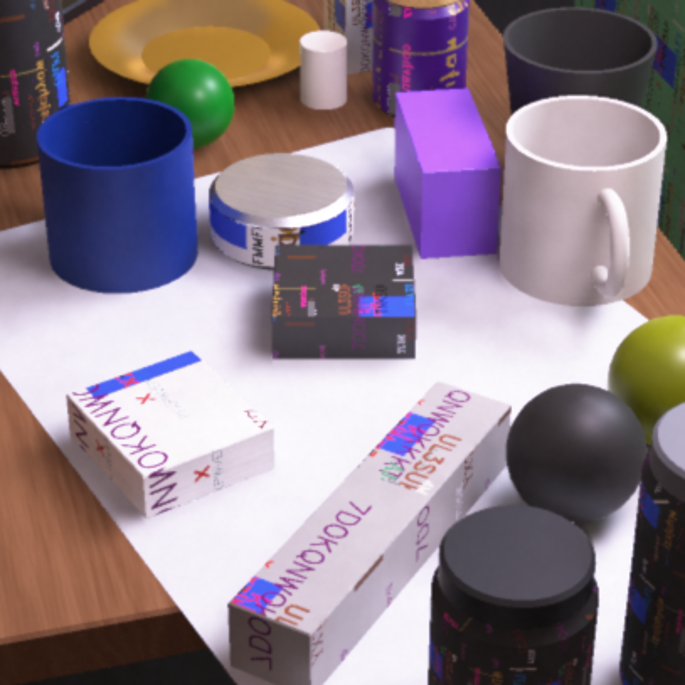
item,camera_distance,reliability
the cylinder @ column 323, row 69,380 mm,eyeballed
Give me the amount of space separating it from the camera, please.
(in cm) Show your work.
Physical size: about 4.9 cm
Opposite edges: (323, 32), (323, 108)
Apparent size = 108 - 32 = 76 px
Focal length: about 1910 px
Distance from the camera = focal length * physical size / apparent size = 1910 * 4.9 / 76 = 123.1 cm
